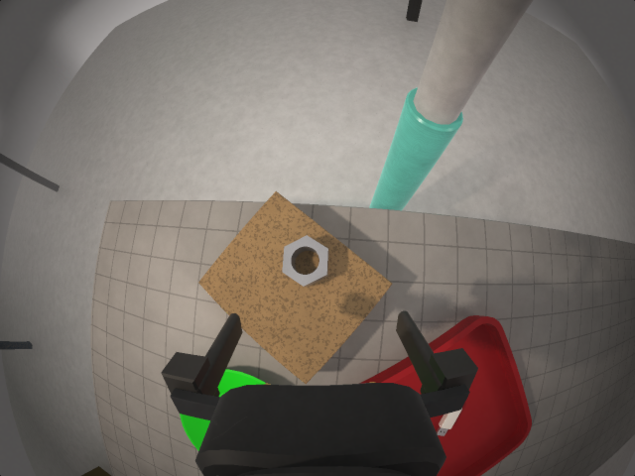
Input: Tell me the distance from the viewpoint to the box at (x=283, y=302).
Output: Roughly 8.8 in
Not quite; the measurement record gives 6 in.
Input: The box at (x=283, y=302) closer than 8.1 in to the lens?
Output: Yes
